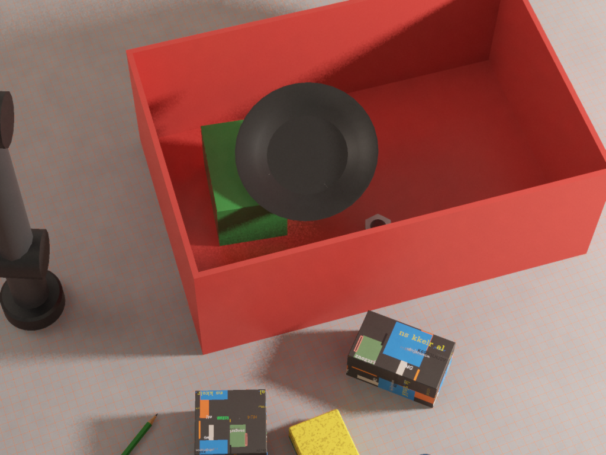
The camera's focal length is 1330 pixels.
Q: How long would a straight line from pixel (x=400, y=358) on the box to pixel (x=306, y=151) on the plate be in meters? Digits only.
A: 0.34
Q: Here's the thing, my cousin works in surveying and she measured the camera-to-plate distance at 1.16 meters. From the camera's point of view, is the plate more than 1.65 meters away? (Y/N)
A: N.
